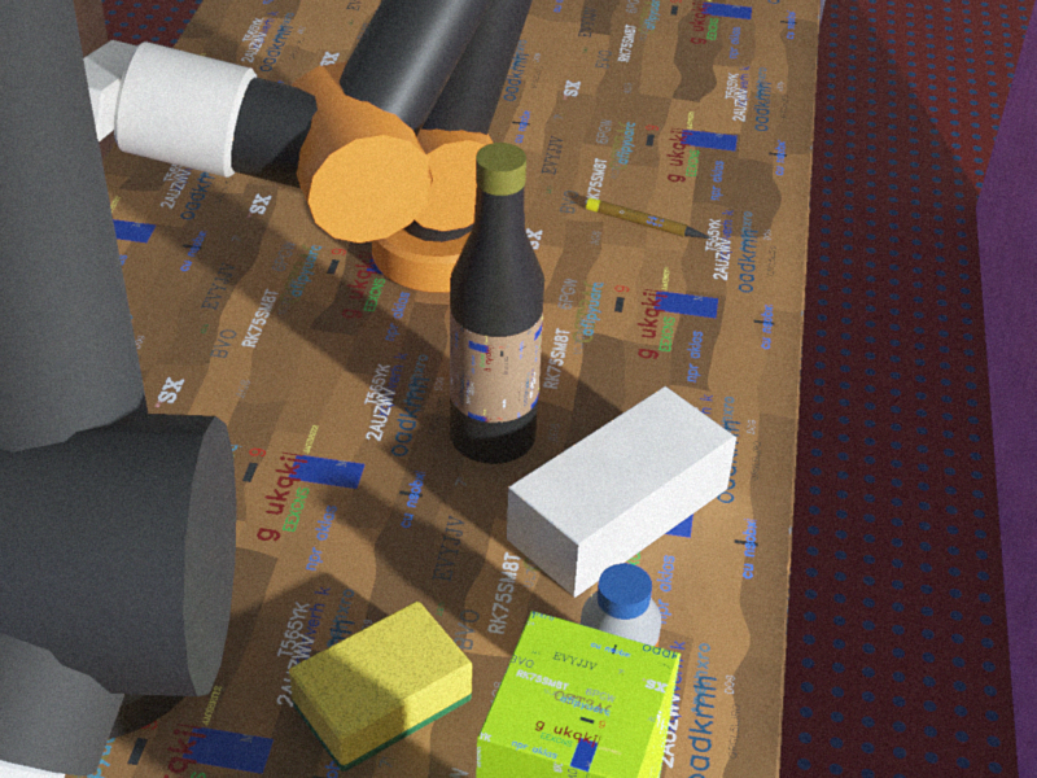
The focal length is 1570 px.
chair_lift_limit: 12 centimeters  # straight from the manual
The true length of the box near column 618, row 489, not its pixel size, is 15 centimeters.
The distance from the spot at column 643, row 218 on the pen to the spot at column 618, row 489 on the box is 34 centimeters.
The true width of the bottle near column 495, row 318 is 6 centimeters.
